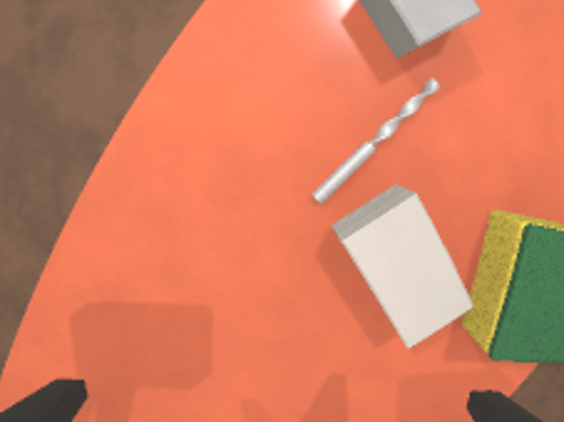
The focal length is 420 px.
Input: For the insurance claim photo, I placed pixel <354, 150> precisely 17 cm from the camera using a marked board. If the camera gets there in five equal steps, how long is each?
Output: That comes to 3.4 cm.
